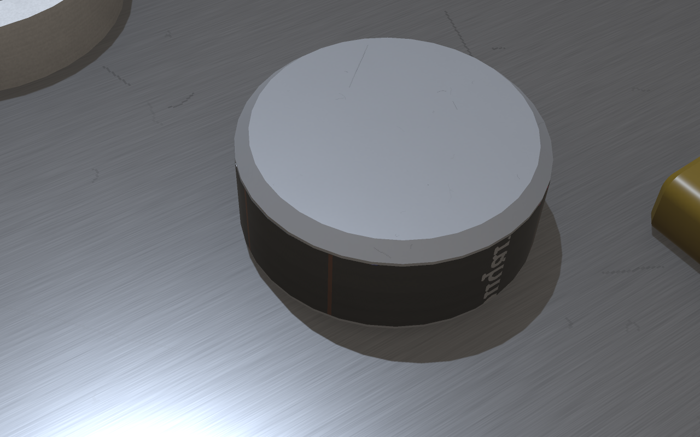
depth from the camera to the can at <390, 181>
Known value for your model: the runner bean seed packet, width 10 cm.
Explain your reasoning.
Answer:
Physical size ≈ 8.0 cm
Edge pixels: (237, 182), (549, 182)
Size in the image = 549 − 237 = 312 px
Focal length ≈ 930 px
Depth = focal length × physical size / size in the image = 930 × 8.0 / 312 = 23.8 cm
